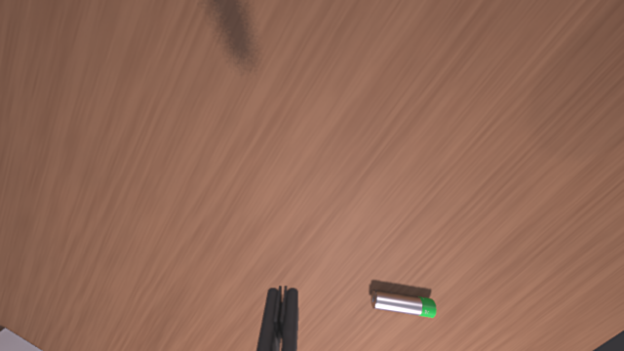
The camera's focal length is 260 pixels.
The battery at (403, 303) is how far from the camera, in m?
Roughly 0.204 m
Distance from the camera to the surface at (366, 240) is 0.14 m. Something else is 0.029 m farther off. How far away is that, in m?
0.169 m
